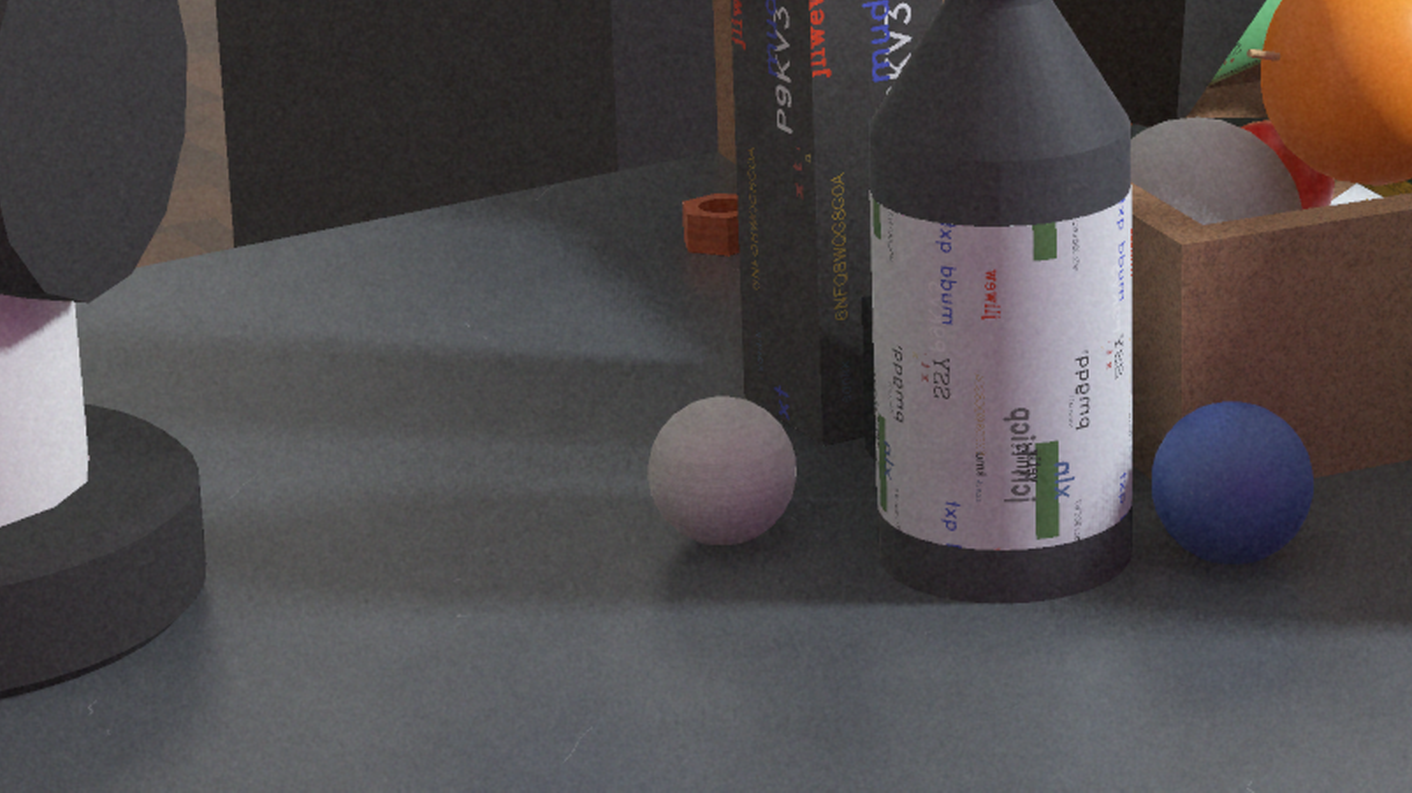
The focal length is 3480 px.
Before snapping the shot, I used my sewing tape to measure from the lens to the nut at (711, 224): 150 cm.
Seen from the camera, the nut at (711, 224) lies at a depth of 150 cm.
